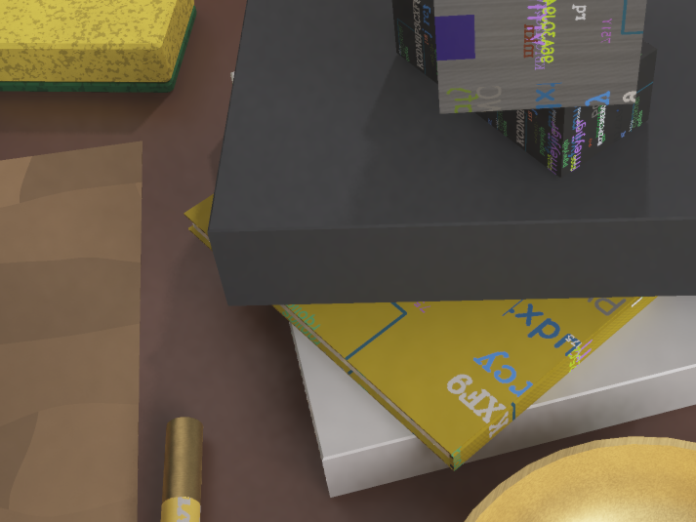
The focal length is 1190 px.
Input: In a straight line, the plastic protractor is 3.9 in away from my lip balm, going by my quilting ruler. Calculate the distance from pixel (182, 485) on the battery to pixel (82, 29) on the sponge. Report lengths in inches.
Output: ~10.3 in.
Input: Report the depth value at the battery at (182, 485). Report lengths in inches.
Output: ~17.5 in.
